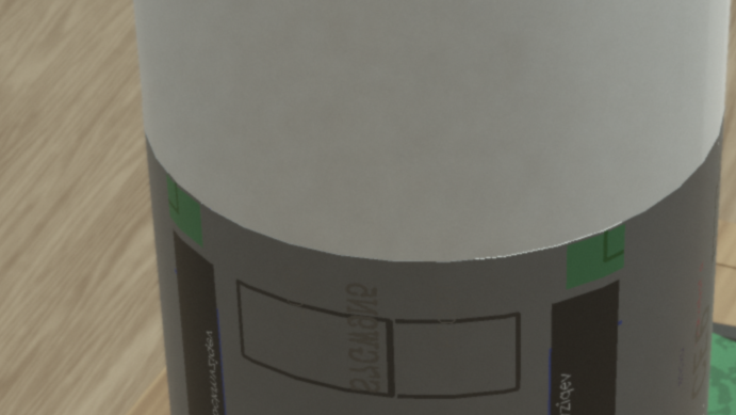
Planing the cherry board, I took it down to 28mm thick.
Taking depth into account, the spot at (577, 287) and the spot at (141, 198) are 1011mm apart.
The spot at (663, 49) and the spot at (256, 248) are 64mm apart.
